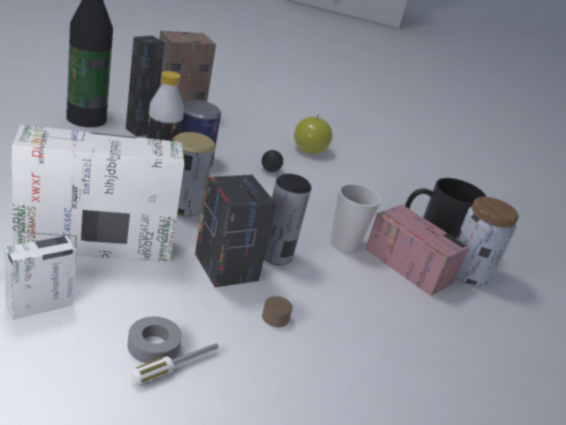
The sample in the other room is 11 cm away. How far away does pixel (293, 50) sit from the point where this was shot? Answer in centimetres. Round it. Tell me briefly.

194 cm or so.

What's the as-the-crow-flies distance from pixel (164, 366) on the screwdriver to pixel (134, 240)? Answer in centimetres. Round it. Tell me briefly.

My estimate is 22 cm.

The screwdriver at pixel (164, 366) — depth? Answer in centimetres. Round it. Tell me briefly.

Somewhere near 72 cm.

